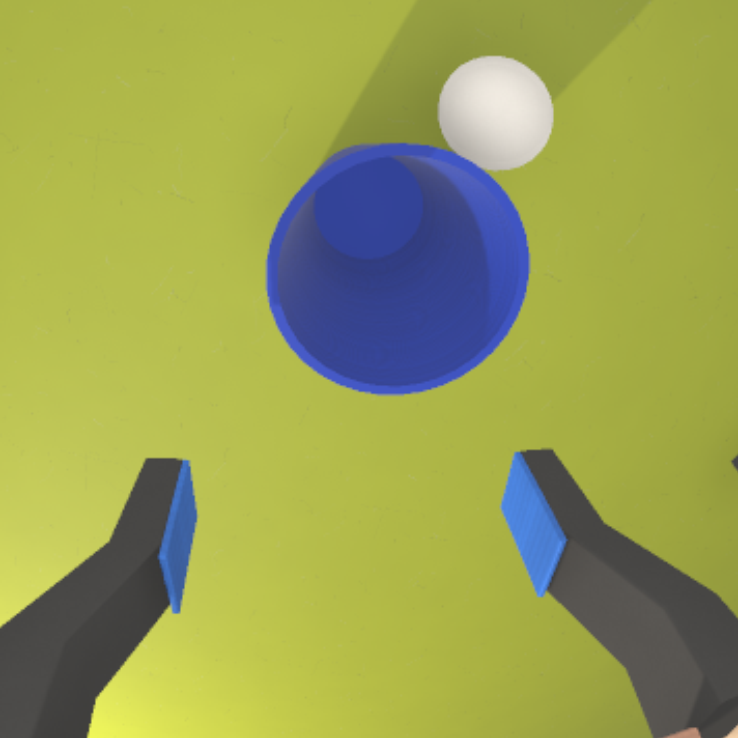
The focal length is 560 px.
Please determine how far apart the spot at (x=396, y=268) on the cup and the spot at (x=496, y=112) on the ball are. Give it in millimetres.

~74 millimetres.

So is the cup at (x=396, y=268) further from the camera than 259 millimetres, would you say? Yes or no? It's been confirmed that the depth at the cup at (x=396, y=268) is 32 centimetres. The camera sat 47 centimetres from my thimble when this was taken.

Yes.

